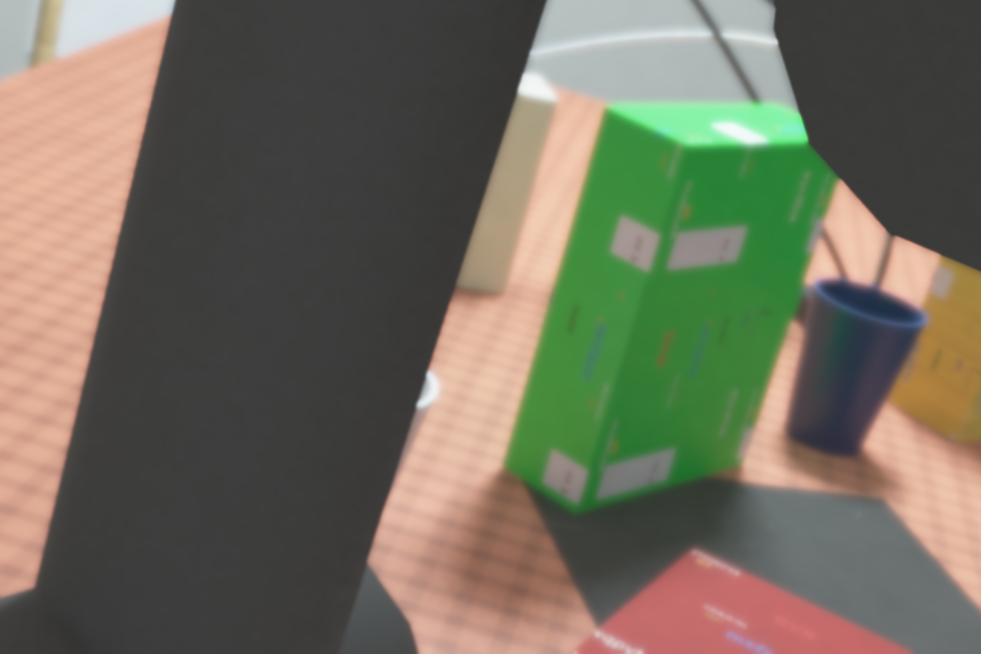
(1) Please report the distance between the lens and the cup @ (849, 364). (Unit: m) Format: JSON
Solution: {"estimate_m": 1.067}
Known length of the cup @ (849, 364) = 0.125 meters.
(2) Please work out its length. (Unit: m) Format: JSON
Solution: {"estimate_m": 0.125}
